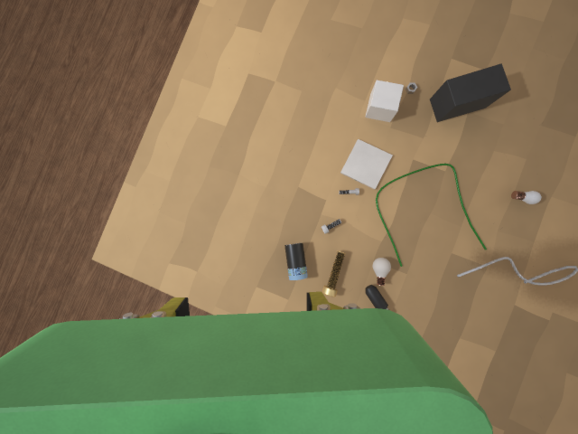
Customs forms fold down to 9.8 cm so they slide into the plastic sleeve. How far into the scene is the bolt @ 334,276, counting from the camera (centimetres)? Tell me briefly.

In camera coordinates, the bolt @ 334,276 has a depth of 45.6 cm.

